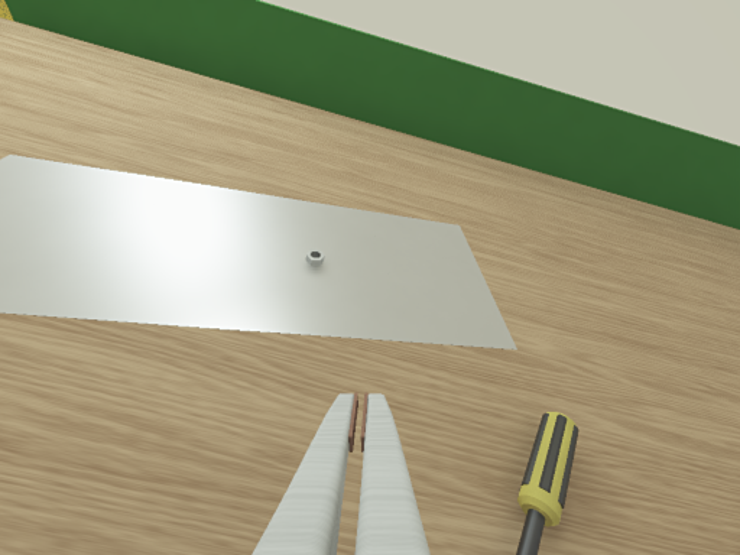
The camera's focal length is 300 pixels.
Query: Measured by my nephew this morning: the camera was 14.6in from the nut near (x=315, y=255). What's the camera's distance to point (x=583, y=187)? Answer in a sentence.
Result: Relative to the camera, point (x=583, y=187) sits at a depth of 31in.
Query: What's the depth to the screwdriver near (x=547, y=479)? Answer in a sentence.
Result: The screwdriver near (x=547, y=479) has a depth from the camera of 8.7in.
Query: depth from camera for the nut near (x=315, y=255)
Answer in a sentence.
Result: The camera is separated from the nut near (x=315, y=255) by 14.6in.
